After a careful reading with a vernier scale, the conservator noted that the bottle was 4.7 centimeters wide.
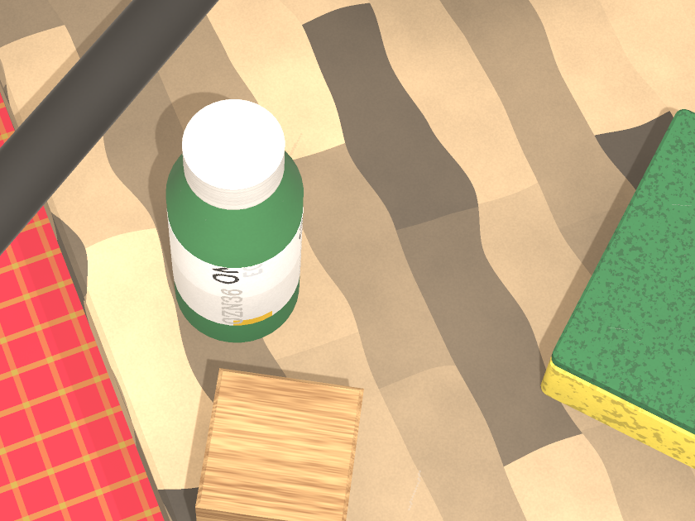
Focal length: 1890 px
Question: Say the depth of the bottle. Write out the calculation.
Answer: Real size = 4.7 cm (as stated)
Edges: (168, 220), (302, 220)
Size in the image = 302 - 168 = 134 px
Distance = focal length × real size / size in the image = 1890 × 4.7 / 134 = 66.3 cm
